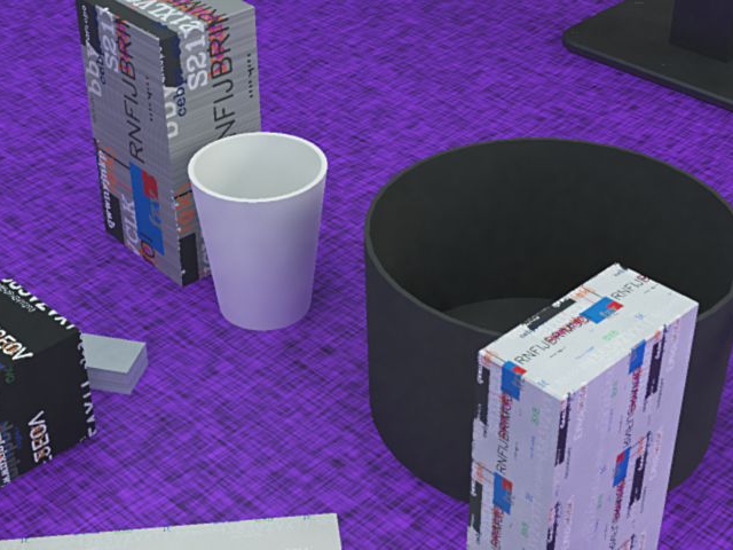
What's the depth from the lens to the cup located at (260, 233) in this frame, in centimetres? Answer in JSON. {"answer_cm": 77.7}
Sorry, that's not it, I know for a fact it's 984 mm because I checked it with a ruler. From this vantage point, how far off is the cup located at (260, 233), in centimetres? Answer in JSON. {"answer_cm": 98.4}
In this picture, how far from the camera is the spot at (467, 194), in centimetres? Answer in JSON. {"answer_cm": 101.3}
